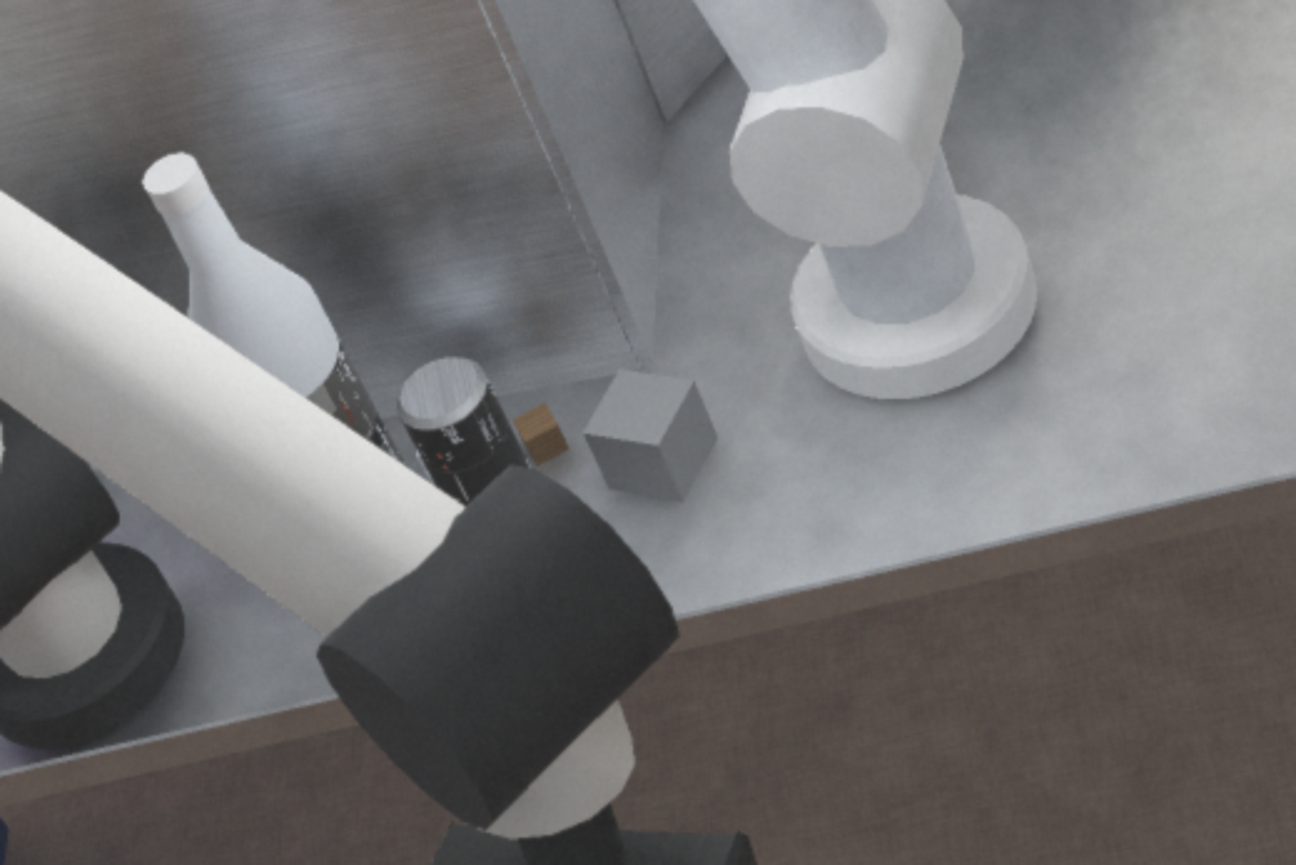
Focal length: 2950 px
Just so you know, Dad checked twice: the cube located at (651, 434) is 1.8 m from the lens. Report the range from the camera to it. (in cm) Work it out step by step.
Distance from the camera = 180.0 cm (as stated)
No estimate is needed, so the answer is 180.0 cm.
